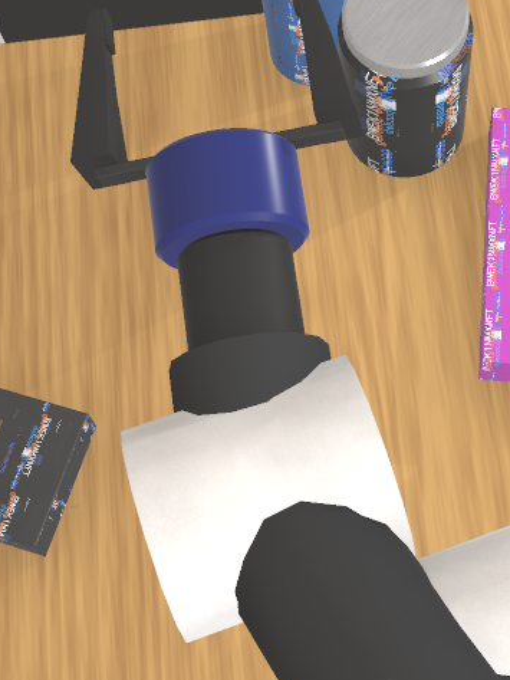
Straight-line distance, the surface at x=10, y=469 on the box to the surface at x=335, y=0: 14.2 inches.
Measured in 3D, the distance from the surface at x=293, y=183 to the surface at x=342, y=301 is 9 inches.
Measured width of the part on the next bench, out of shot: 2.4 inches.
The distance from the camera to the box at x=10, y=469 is 34.5 inches.
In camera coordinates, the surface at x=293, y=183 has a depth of 27.8 inches.
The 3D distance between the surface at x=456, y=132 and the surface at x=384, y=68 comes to 4.6 inches.
